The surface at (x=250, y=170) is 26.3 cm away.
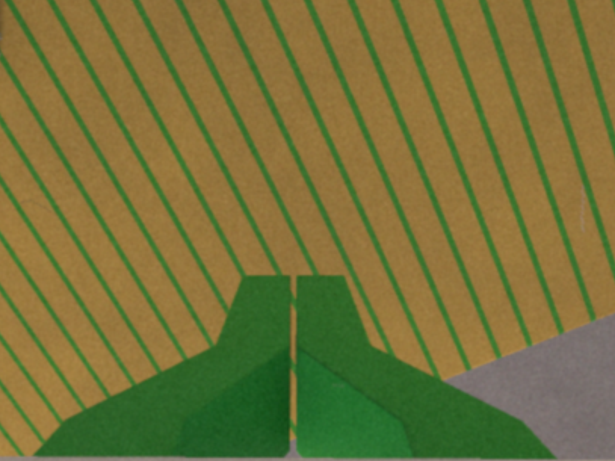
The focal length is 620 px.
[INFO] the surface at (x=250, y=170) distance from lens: 26.3 cm
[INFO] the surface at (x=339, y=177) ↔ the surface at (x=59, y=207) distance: 12.1 cm
